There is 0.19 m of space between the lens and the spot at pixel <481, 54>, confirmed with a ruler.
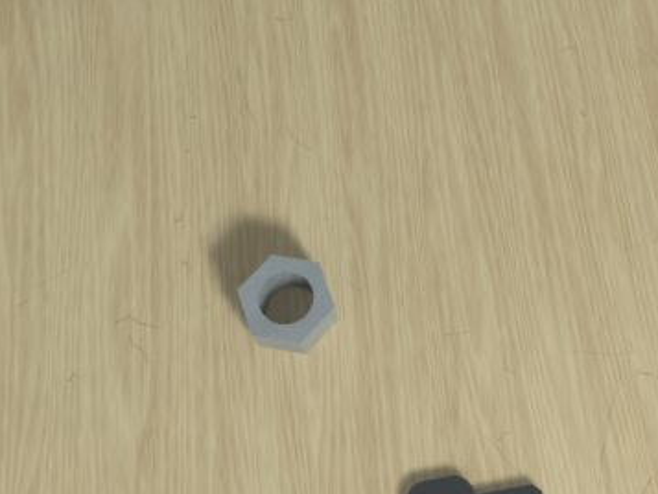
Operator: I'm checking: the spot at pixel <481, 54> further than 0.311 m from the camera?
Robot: No
